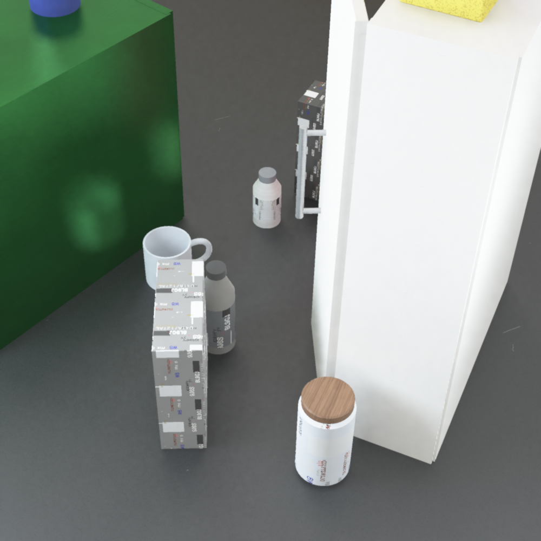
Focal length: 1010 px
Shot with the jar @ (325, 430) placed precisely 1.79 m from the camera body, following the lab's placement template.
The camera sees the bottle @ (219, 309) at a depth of 2.06 m.
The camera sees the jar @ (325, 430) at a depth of 1.79 m.
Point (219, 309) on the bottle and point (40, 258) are 0.39 m apart.
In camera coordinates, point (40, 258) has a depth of 2.11 m.
